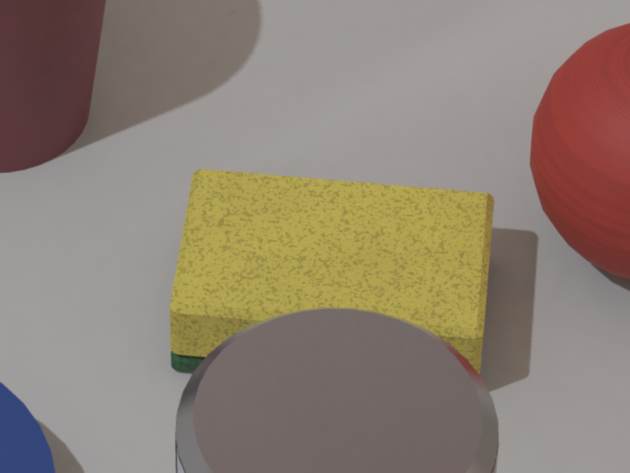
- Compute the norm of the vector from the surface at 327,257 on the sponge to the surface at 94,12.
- 0.1m.
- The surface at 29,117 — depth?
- 0.897m.
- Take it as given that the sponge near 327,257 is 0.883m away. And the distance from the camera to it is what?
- 0.883m.
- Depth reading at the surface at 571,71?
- 0.889m.
